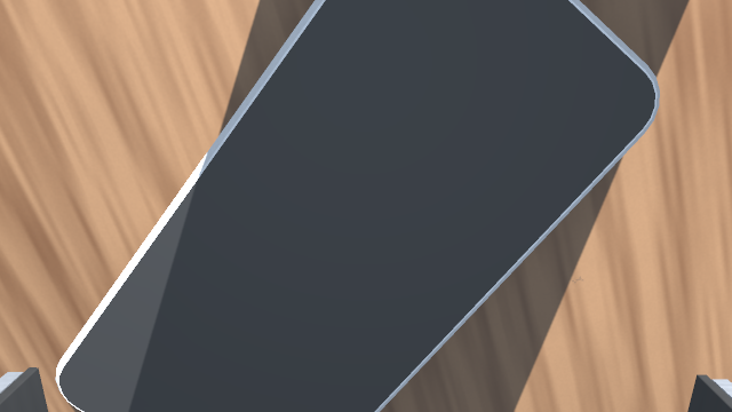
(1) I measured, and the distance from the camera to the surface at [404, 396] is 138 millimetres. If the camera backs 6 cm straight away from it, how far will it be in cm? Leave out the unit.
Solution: 19.8
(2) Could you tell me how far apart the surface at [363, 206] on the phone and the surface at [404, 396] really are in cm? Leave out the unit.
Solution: 6.1
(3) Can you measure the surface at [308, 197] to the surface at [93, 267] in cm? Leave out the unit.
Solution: 6.2
